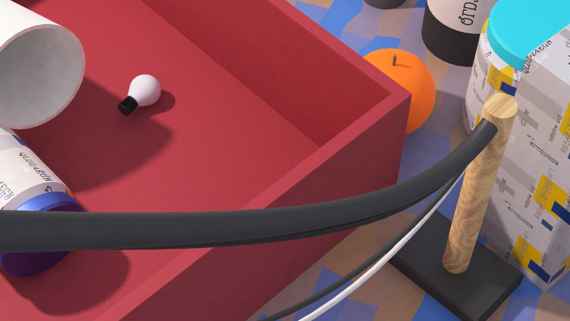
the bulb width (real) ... 2 cm
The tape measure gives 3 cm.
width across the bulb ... 3 cm
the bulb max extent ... 4 cm
